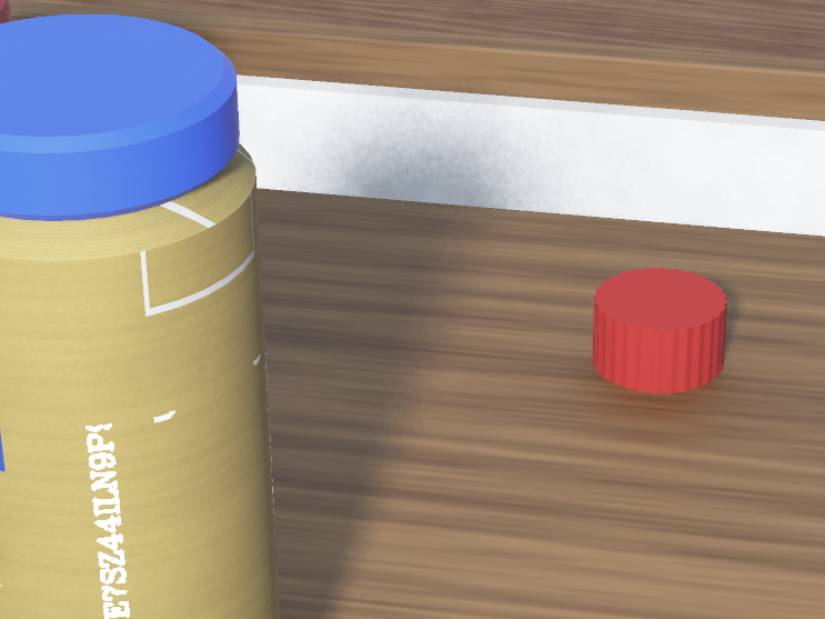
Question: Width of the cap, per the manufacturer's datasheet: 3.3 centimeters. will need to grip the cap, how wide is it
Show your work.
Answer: Real span ≈ 3.3 cm (given)
Answer: 3.3 cm
